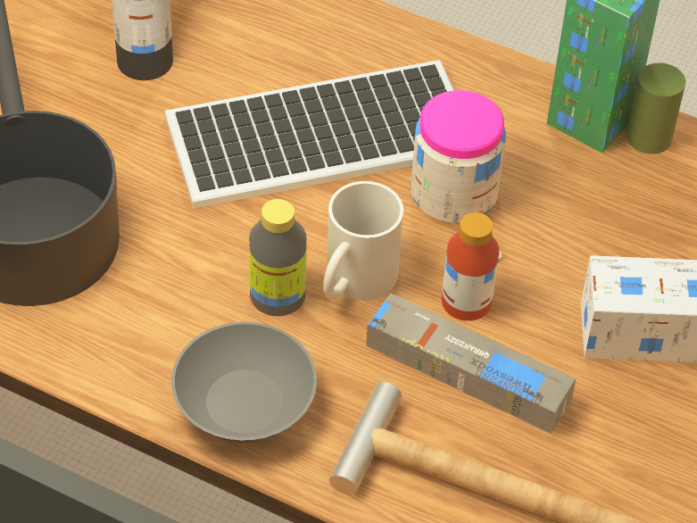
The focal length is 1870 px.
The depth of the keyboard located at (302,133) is 1.9 meters.
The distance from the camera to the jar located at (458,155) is 1.8 meters.
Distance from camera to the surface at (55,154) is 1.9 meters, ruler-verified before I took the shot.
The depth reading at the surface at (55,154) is 1.9 meters.
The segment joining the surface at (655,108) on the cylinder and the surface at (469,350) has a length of 0.4 meters.
